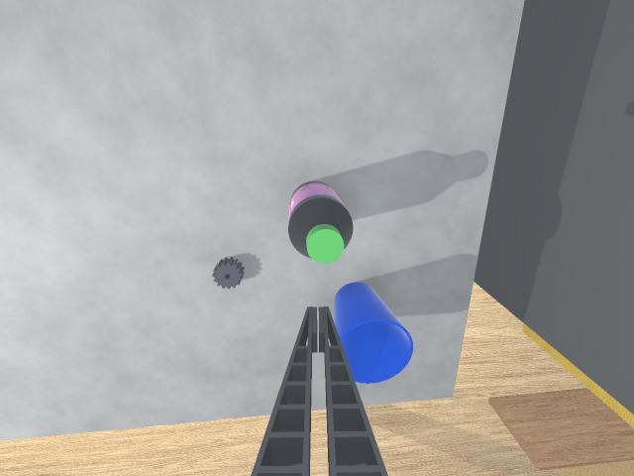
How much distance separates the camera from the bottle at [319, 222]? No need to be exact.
around 24 cm

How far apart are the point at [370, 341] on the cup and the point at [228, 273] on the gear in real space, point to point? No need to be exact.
around 21 cm

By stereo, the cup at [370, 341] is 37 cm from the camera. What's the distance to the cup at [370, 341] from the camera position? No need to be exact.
37 cm

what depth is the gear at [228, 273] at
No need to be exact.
around 35 cm

